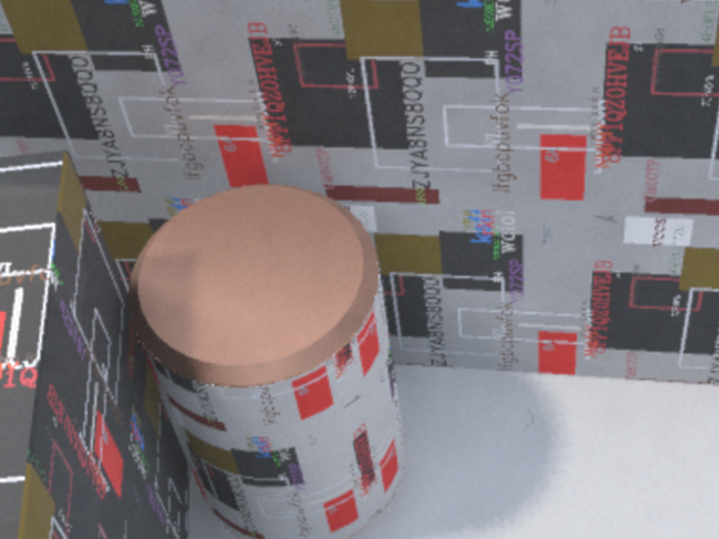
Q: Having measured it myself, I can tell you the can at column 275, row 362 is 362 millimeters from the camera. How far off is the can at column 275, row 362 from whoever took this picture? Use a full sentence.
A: The camera sees the can at column 275, row 362 at a depth of 362 millimeters.
